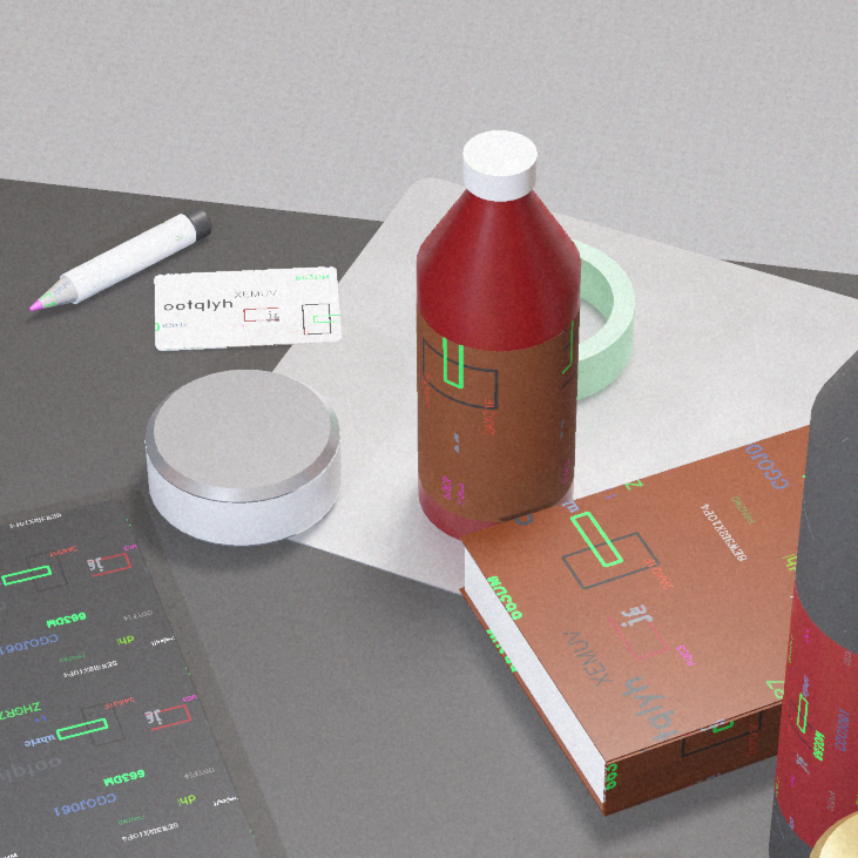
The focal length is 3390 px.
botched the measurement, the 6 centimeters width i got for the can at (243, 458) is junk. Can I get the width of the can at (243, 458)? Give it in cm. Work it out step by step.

Depth ≈ 147.3 cm
Edges: (147, 462), (339, 453)
Size in pixels = √((339 - 147)² + (462 - 453)²) = 192 px
Real size = depth × size in pixels / focal length = 147.3 × 192 / 3390 = 8.3 cm
